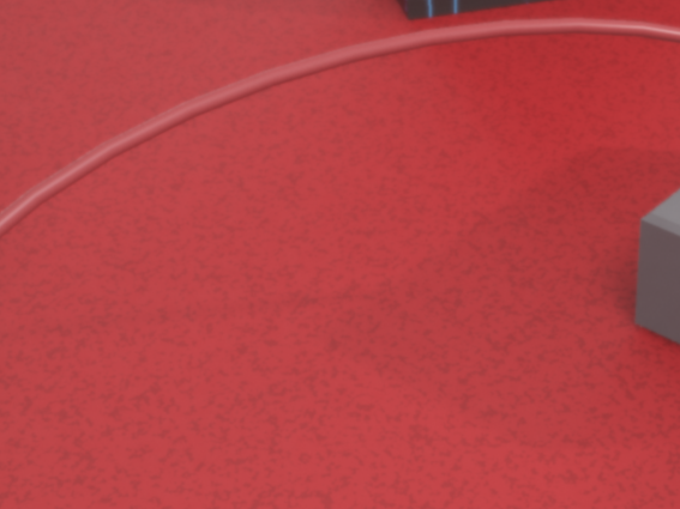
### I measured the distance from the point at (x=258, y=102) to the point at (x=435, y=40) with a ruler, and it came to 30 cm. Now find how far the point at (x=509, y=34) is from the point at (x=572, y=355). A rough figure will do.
16 cm

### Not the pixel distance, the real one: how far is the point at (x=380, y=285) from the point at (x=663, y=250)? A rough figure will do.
12 cm

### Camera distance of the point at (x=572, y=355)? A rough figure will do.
63 cm

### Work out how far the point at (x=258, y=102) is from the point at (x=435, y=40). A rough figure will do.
30 cm

